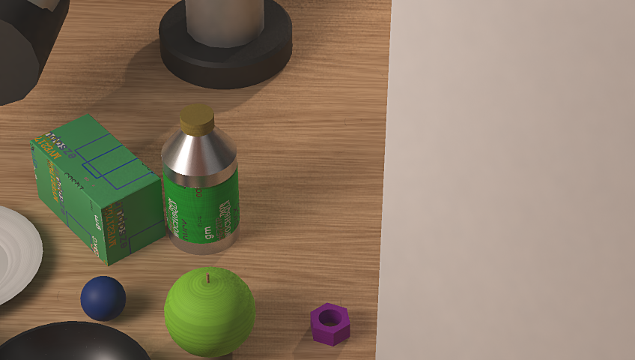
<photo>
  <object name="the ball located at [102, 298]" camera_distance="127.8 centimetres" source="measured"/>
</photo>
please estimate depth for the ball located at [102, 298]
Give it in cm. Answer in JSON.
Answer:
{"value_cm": 127.8}
